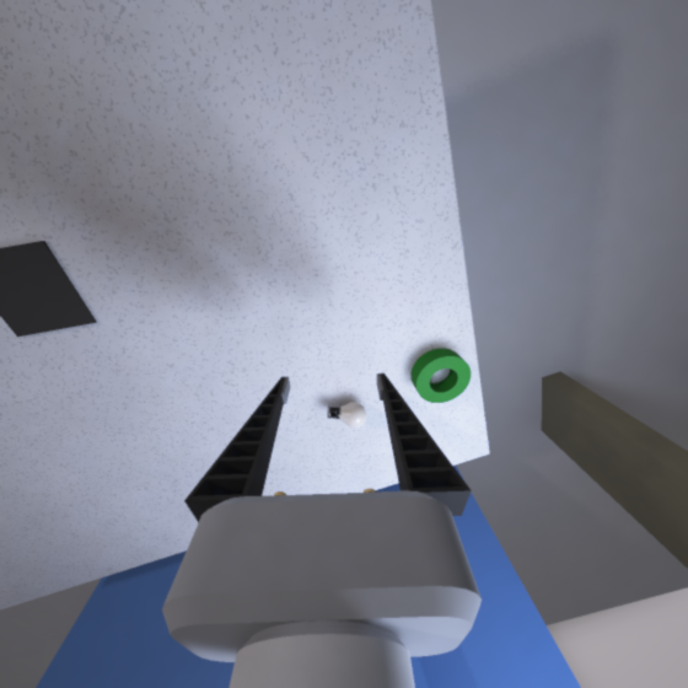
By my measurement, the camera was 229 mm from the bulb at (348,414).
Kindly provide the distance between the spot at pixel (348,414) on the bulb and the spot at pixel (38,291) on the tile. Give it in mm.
242 mm
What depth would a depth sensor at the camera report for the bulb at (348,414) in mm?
229 mm
